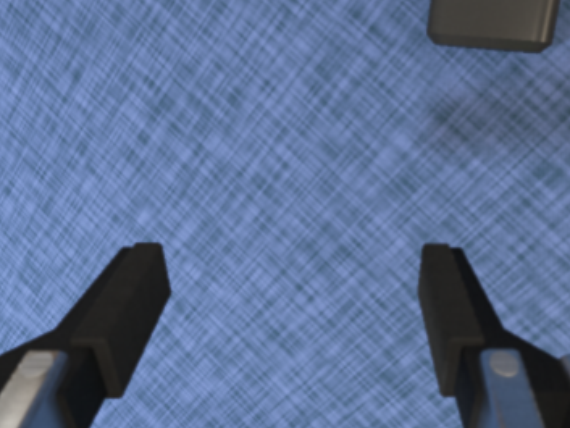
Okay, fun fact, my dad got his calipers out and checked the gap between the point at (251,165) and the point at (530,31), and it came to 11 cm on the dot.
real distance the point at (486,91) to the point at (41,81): 19 cm.
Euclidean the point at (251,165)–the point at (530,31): 11 cm.
